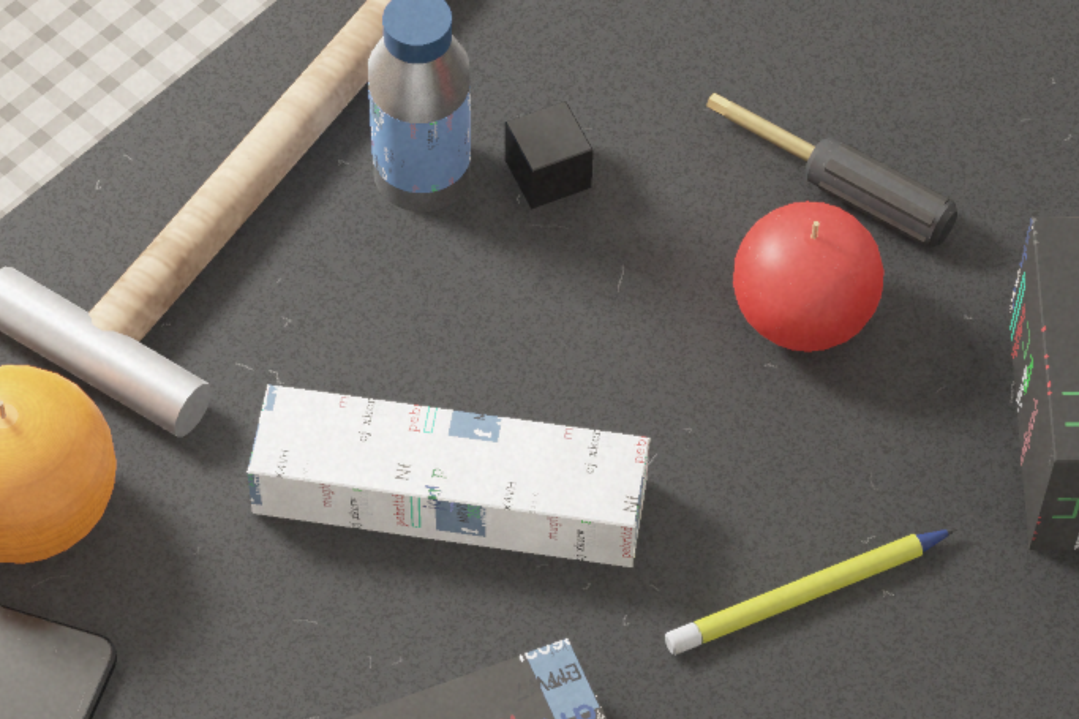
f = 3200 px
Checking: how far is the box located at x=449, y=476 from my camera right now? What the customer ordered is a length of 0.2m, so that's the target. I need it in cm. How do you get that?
Actual size ≈ 16.7 cm
Endpoints: (254, 447), (641, 502)
Size in pixels = √((641 - 254)² + (502 - 447)²) = 391 px
Depth = focal length × actual size / size in pixels = 3200 × 16.7 / 391 = 136.7 cm
